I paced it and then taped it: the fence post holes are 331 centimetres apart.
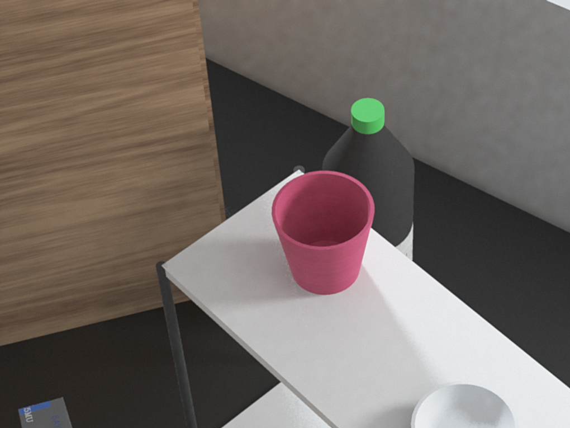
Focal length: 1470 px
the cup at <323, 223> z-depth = 124 centimetres
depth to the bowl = 113 centimetres
